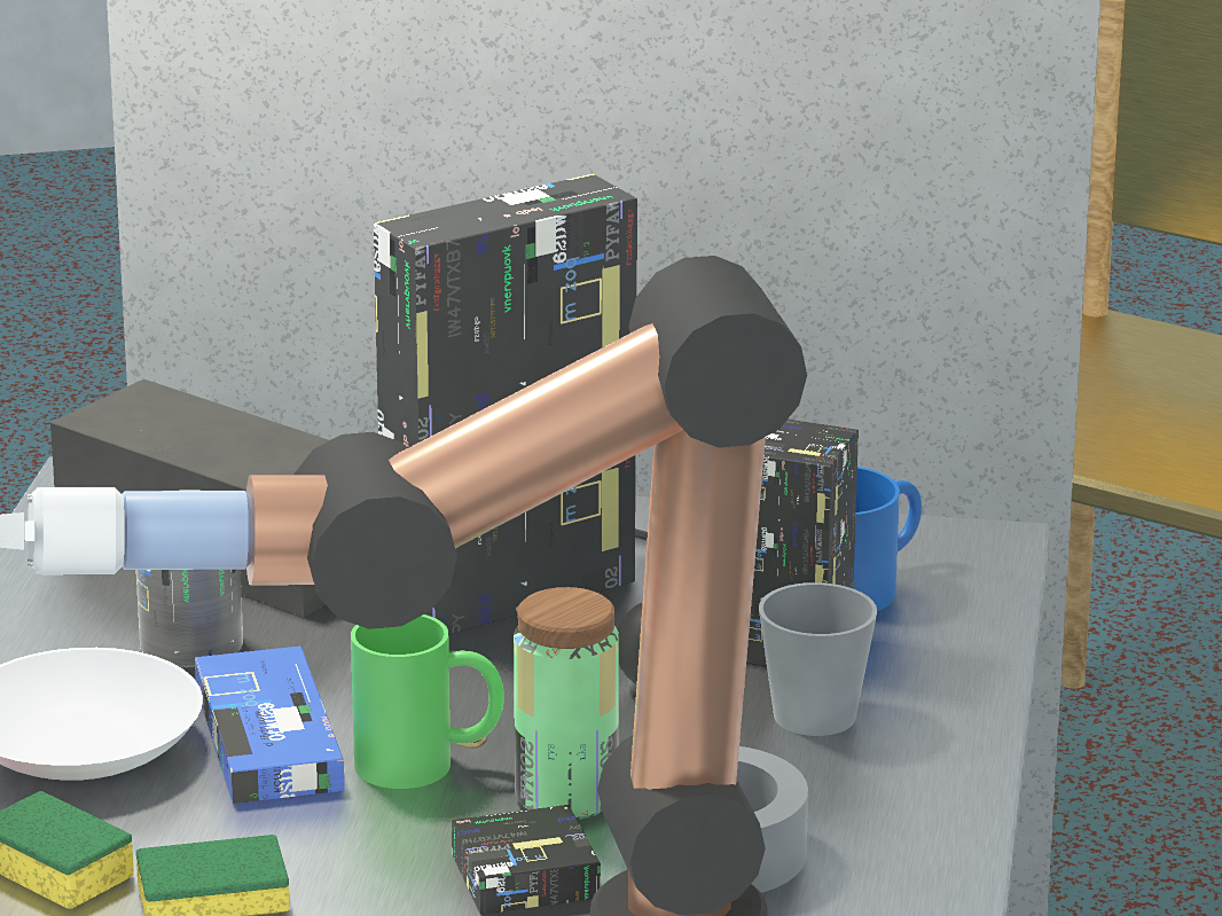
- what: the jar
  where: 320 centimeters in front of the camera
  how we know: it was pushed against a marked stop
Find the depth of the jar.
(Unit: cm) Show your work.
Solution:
Depth = 320.0 cm (as stated)
So the depth is 320.0 cm.
